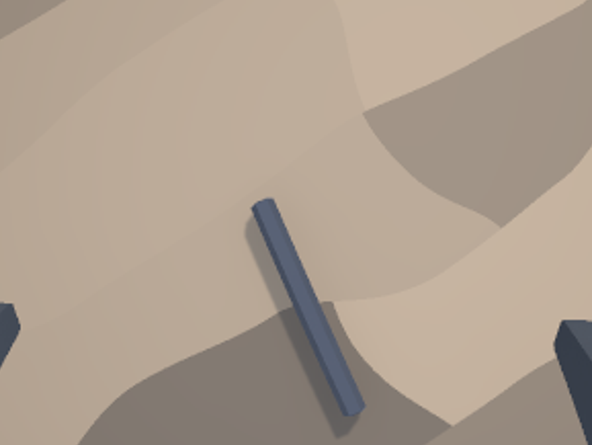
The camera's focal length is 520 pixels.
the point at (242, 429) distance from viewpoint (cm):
12
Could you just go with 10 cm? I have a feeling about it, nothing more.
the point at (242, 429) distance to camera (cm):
12
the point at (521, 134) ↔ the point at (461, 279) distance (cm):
4
